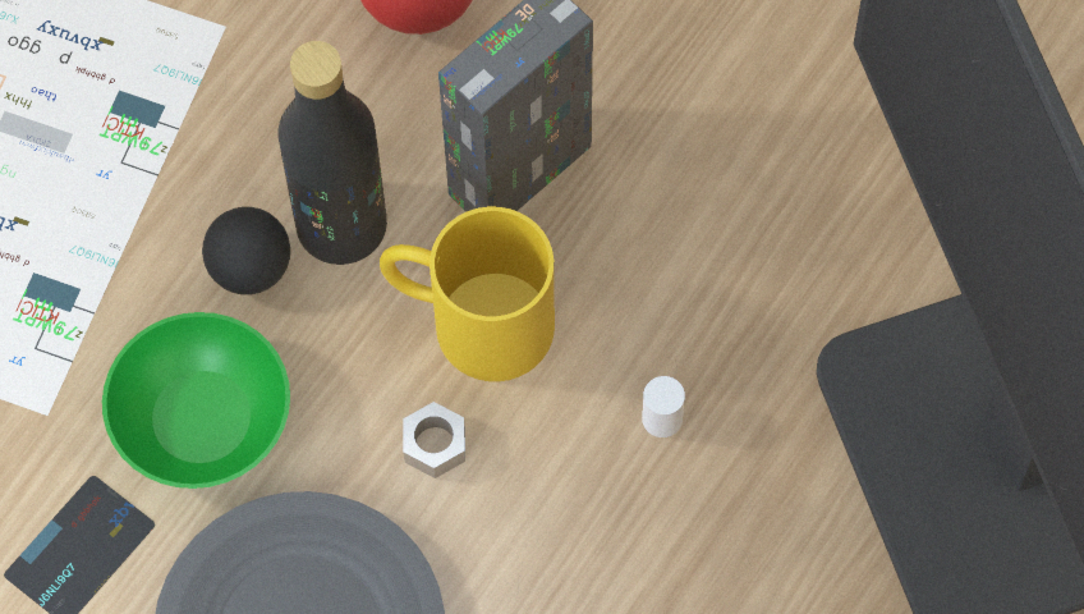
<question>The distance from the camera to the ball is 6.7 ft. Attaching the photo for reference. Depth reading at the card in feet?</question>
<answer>6.6</answer>
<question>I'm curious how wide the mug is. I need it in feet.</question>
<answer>0.3</answer>
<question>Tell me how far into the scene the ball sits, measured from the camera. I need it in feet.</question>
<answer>6.7</answer>
